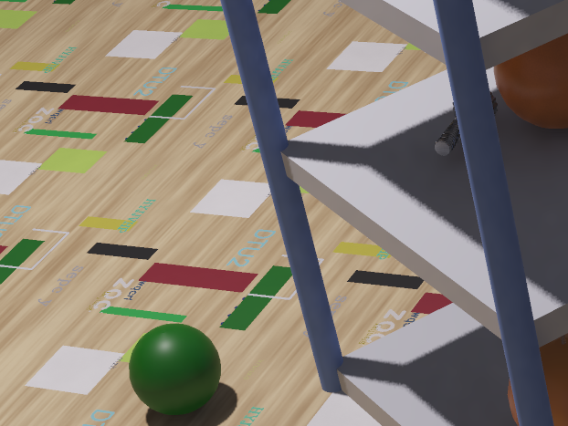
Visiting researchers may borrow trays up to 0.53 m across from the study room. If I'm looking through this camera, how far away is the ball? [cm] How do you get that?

Physical size ≈ 5.5 cm
Edge pixels: (129, 368), (220, 368)
Size in the image = 220 - 129 = 91 px
Focal length ≈ 2190 px
Depth = focal length · physical size / size in the image = 2190 · 5.5 / 91 = 132.4 cm
